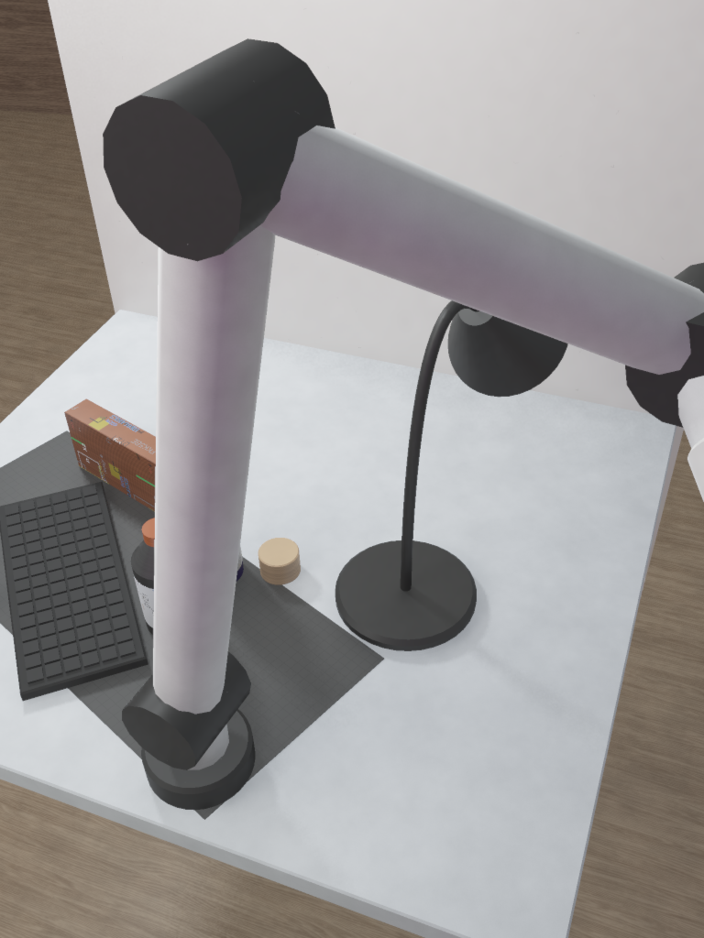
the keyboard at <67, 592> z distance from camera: 1.086 m
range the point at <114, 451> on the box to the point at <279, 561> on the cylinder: 0.261 m
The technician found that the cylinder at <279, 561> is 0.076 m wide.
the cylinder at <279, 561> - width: 0.076 m
